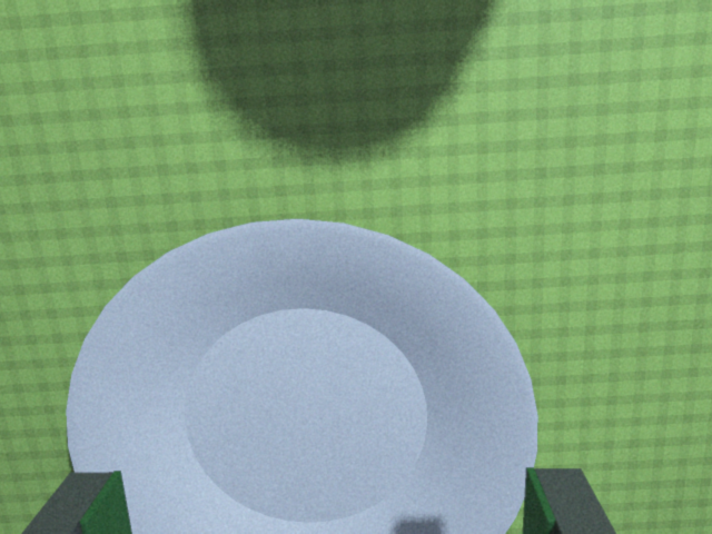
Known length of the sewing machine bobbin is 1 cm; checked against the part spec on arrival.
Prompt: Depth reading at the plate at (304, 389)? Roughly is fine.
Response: The camera is 19 cm from the plate at (304, 389).

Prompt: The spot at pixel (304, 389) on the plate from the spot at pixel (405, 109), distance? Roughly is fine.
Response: Straight line: 10 cm.

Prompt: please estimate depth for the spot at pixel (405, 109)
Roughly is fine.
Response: Looks like 17 cm.

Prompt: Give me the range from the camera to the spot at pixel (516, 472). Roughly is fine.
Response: Around 19 cm.

